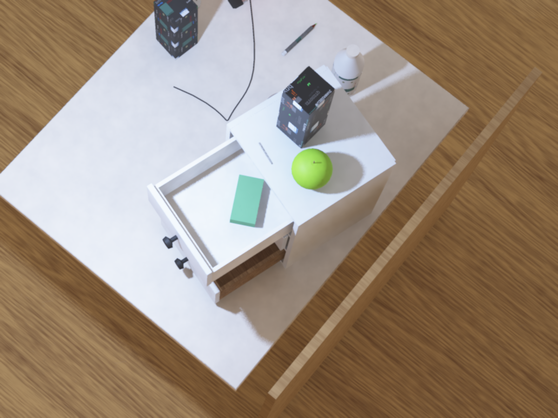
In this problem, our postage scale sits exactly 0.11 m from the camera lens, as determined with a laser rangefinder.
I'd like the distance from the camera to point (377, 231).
3.58 m
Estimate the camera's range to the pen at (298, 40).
2.99 m
